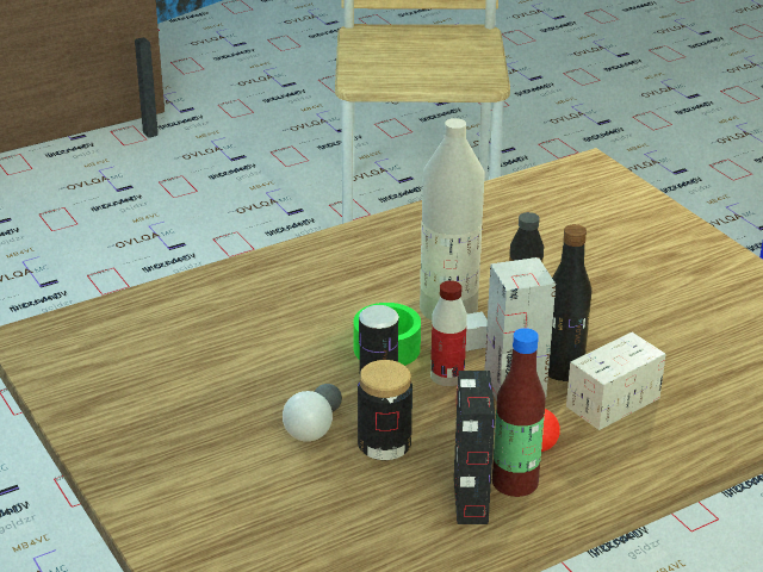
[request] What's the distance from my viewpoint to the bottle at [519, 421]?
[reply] The camera is 1.85 metres from the bottle at [519, 421].
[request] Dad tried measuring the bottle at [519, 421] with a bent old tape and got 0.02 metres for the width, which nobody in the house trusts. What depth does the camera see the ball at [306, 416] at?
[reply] Estimated at 1.97 metres.
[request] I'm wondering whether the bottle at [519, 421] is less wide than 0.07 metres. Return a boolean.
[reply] true
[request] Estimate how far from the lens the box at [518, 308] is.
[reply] Close to 1.99 metres.
